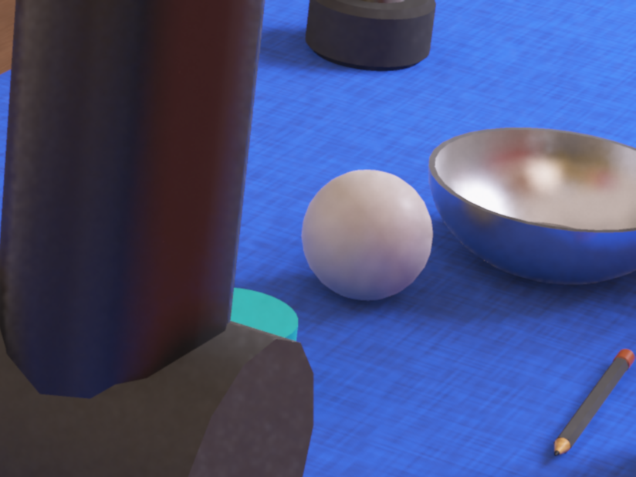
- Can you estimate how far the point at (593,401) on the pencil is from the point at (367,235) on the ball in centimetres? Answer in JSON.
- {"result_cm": 12.2}
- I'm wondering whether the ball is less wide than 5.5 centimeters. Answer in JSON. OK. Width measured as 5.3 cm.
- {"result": true}
